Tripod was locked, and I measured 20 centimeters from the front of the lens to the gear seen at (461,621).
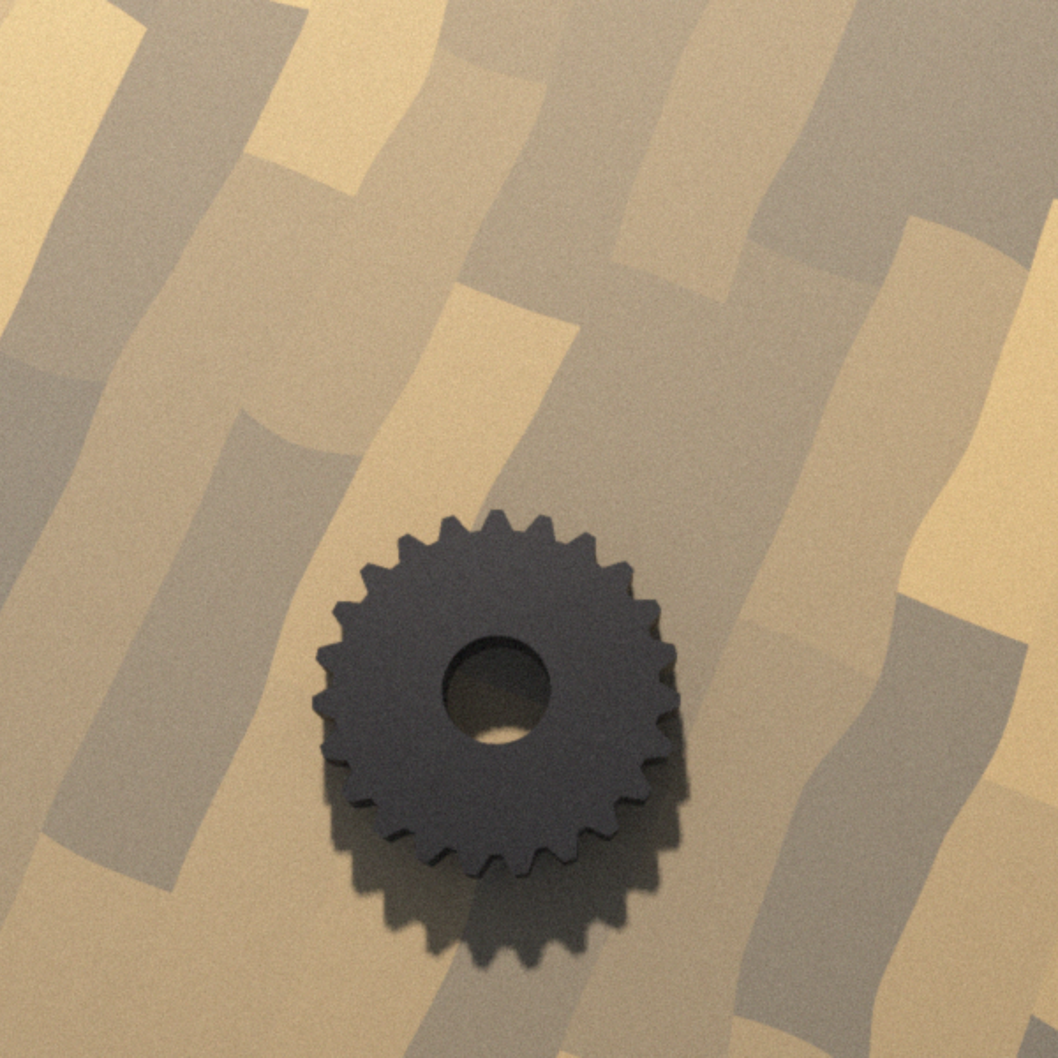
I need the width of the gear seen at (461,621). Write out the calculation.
Depth = 20.0 cm (your figure)
Edges: (342, 628), (661, 765)
Apparent size = sqrt((661 - 342)**2 + (765 - 628)**2) = 347 px
Focal length ~ 2050 px
Real size = depth * apparent size / focal length = 20.0 * 347 / 2050 = 3.4 cm
